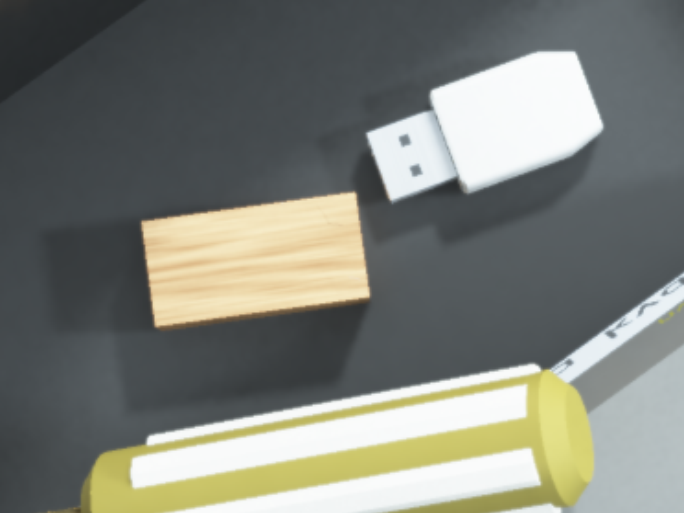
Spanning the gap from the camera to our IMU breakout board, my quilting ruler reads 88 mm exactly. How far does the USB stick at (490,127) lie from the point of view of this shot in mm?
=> 523 mm
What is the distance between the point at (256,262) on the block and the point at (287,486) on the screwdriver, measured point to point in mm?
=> 63 mm
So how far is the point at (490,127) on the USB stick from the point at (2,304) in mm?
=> 86 mm
